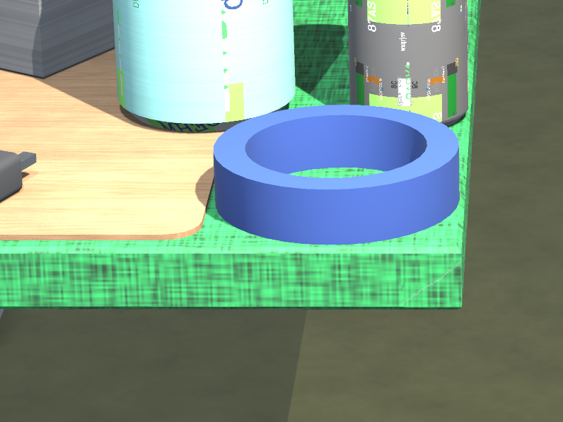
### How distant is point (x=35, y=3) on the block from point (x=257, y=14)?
0.4 ft

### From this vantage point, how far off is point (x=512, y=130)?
13.5 ft

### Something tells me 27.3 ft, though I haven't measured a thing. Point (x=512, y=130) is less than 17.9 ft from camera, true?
yes

